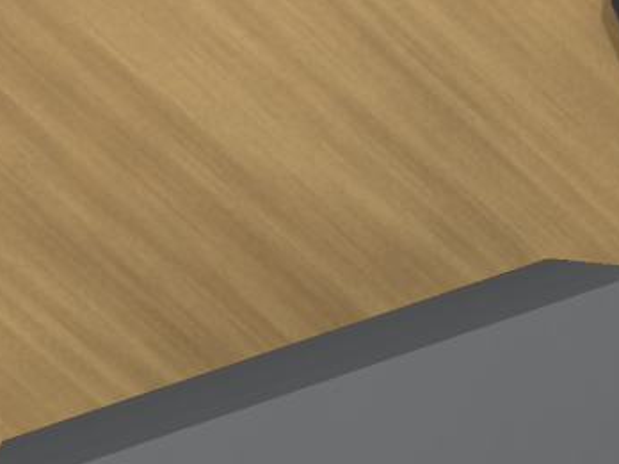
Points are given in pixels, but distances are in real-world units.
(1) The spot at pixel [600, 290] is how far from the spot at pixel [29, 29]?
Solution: Looks like 76 mm.
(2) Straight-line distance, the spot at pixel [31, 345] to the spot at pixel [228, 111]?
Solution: It comes to 39 mm.
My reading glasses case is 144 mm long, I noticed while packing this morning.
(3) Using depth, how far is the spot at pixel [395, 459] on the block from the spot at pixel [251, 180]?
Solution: About 42 mm apart.
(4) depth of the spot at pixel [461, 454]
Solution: 113 mm, roughly.
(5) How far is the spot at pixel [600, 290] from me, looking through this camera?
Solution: Maybe 116 mm.
